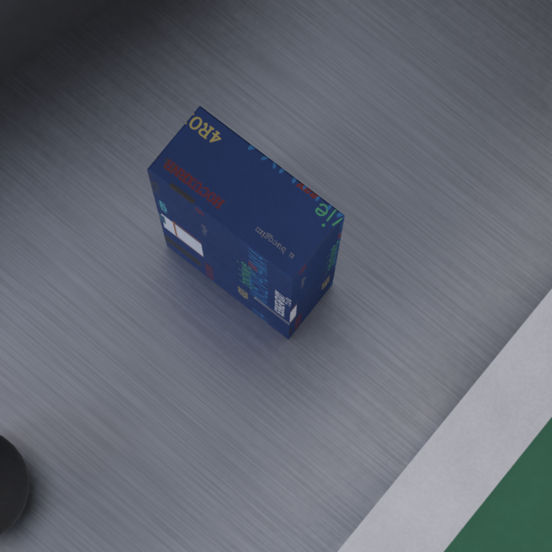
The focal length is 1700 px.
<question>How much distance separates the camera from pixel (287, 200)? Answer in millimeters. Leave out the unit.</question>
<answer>777</answer>
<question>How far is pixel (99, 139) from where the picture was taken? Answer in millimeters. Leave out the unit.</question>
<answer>945</answer>
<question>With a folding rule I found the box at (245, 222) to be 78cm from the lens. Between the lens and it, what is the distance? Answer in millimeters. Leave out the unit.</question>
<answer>780</answer>
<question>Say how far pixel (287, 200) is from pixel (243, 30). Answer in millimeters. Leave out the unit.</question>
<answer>213</answer>
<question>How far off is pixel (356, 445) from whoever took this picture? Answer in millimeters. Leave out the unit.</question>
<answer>916</answer>
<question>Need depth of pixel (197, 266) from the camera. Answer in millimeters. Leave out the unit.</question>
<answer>927</answer>
